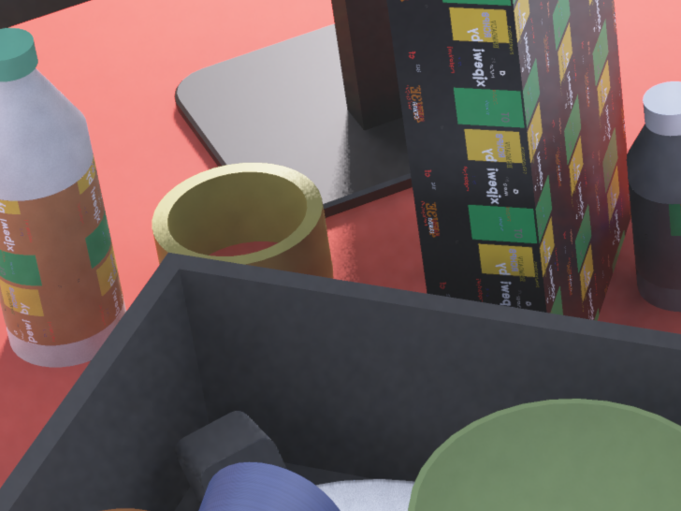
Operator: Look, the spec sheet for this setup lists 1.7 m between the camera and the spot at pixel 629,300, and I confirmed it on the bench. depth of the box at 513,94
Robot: About 1.49 m
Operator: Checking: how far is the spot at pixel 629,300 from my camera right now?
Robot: 1.7 m
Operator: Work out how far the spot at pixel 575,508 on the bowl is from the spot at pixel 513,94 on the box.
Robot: About 0.2 m
